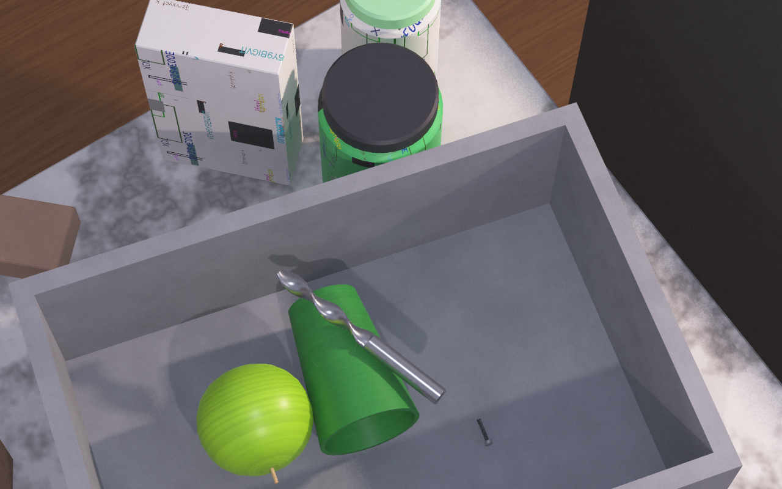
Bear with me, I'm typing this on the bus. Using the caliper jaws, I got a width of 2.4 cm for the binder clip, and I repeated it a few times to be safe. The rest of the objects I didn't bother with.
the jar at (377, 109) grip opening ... 8.1 cm
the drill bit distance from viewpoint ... 111.5 cm
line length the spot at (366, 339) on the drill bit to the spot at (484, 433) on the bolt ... 11 cm
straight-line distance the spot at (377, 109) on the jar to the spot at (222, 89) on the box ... 10.4 cm
